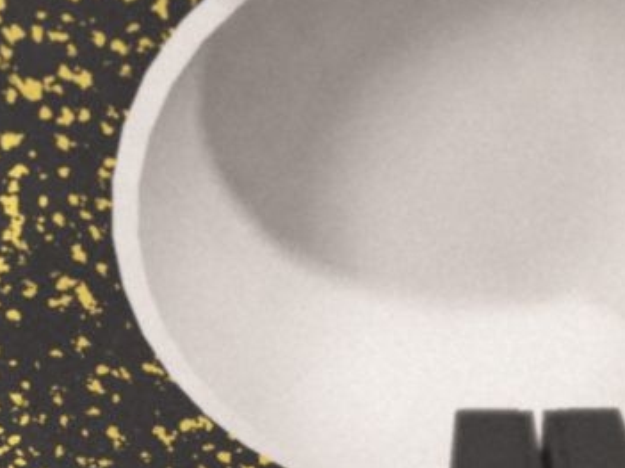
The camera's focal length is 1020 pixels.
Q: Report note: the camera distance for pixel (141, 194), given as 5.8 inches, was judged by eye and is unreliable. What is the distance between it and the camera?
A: 5.1 inches.
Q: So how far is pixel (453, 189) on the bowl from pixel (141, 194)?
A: Approximately 1.7 inches.
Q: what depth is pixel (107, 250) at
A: 6.4 inches.
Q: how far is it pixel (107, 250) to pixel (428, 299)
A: roughly 1.9 inches
